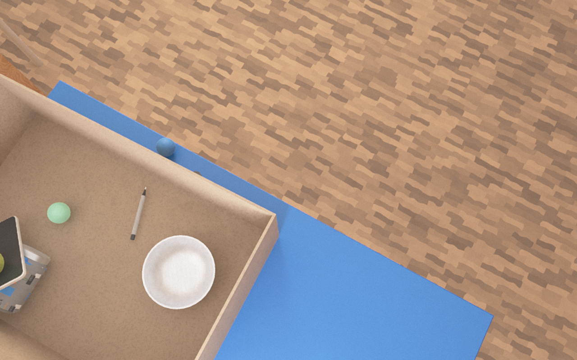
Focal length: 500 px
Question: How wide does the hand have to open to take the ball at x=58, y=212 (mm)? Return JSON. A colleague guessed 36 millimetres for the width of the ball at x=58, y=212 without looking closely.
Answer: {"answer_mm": 42}

